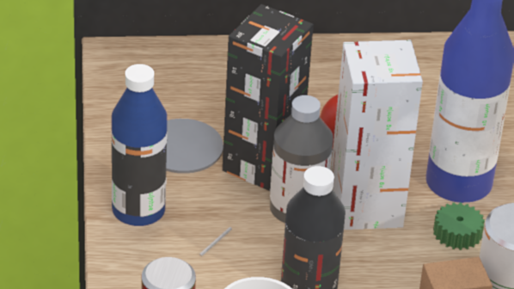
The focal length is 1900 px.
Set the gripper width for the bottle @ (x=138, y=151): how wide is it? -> 0.06 m, roughly.
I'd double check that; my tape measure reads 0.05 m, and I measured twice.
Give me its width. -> 0.05 m
